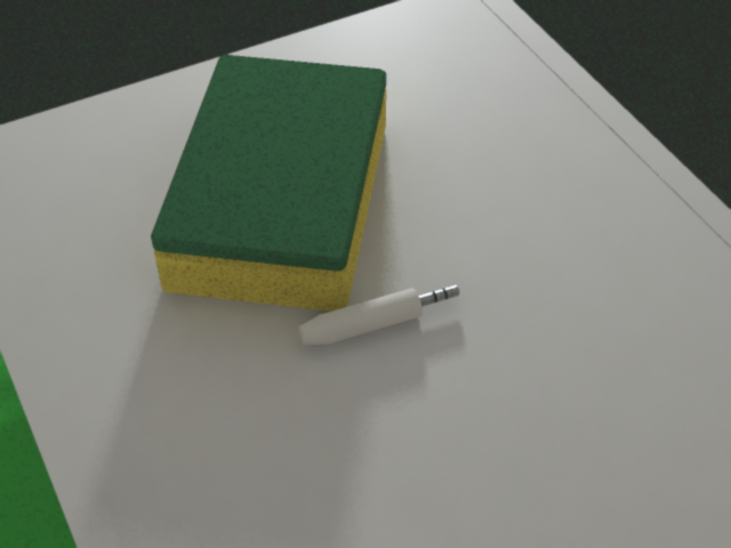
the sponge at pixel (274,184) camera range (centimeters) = 35
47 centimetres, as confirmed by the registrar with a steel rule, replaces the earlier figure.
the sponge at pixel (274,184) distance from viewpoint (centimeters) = 47
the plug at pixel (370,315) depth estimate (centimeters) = 45
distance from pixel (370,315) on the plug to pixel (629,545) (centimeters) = 13
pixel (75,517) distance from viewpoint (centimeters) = 40
